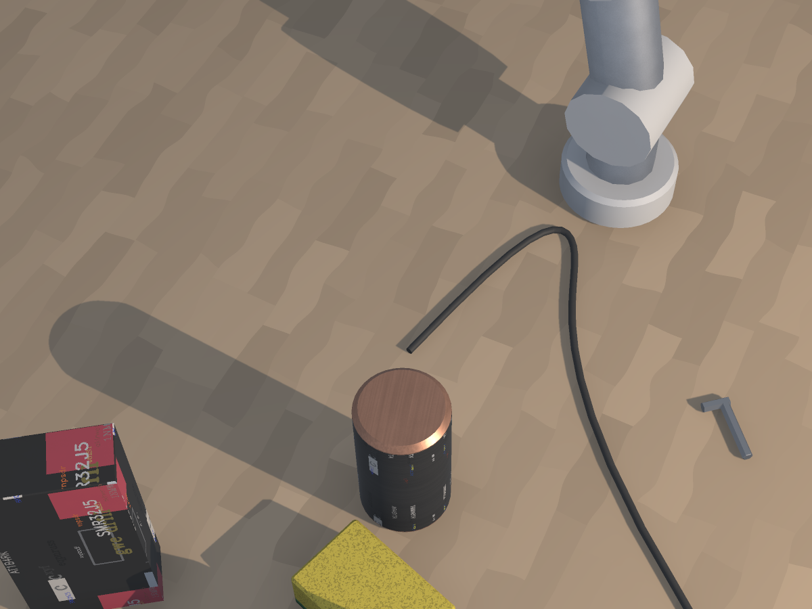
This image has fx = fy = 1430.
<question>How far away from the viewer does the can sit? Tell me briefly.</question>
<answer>That's 92.1 cm.</answer>
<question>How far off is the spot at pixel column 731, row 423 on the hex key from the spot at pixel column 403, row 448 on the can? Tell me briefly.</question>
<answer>It comes to 27.8 cm.</answer>
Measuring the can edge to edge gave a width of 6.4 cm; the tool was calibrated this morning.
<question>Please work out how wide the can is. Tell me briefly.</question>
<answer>From what you told me, 6.4 cm.</answer>
